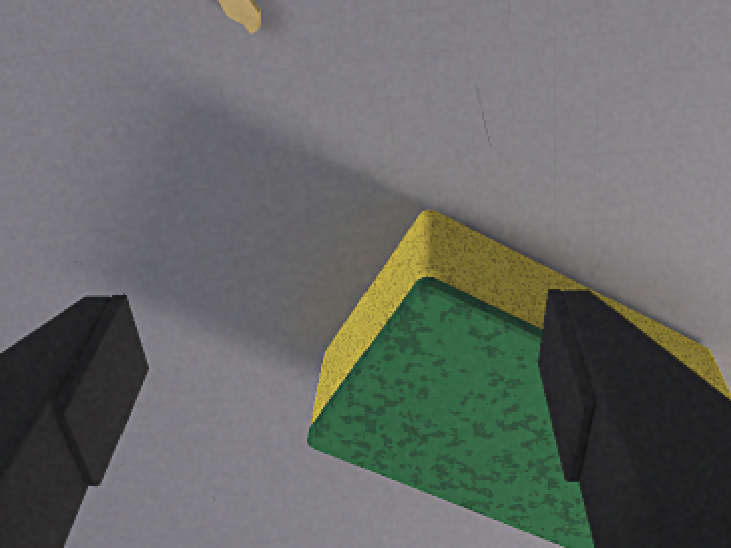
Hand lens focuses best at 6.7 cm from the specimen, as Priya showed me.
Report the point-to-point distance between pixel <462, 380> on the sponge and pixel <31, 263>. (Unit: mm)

140

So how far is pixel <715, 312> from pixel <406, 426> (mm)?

102

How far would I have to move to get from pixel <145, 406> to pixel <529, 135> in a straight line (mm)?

169

